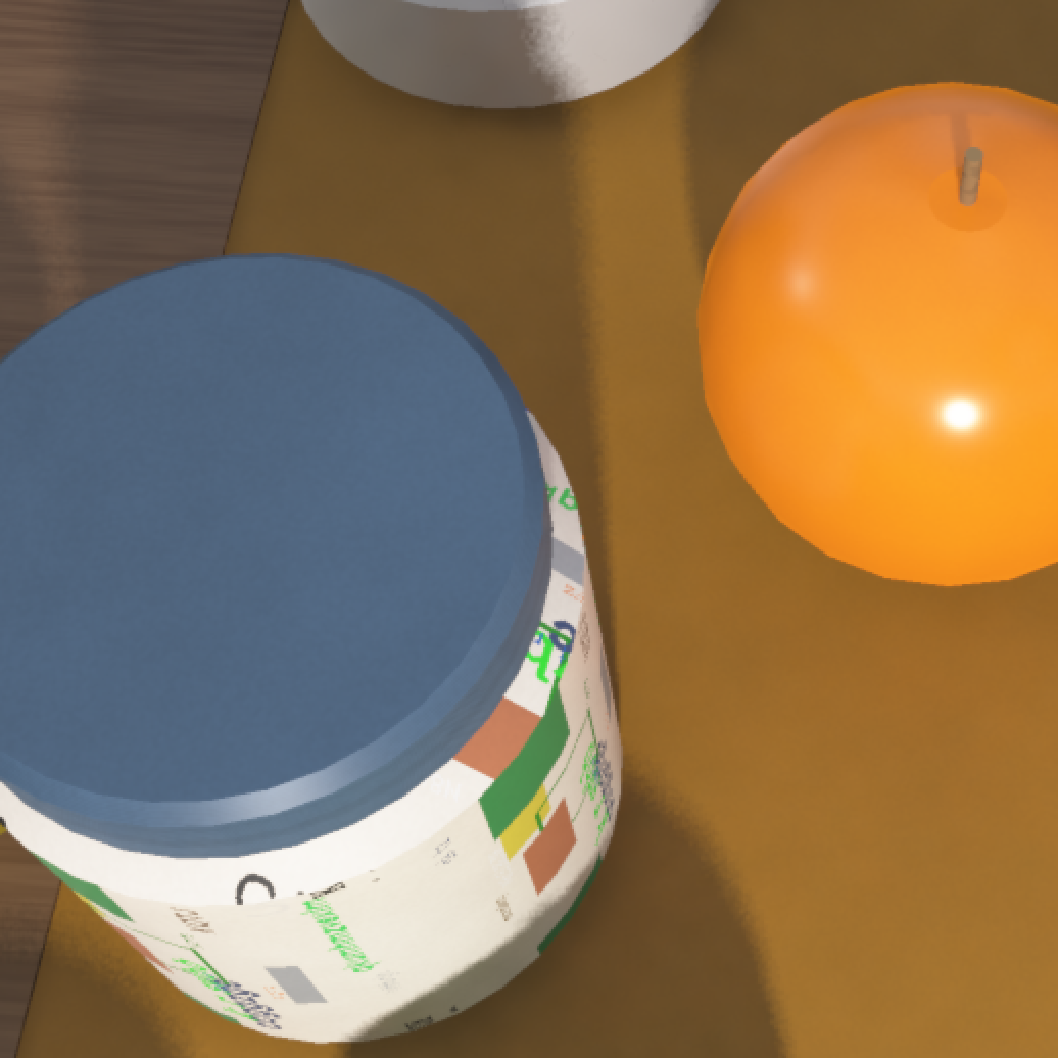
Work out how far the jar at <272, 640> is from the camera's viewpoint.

211 millimetres

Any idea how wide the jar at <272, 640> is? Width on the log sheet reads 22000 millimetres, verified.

I think there's been a mix-up: it looks like 75 millimetres, not 22000 millimetres.

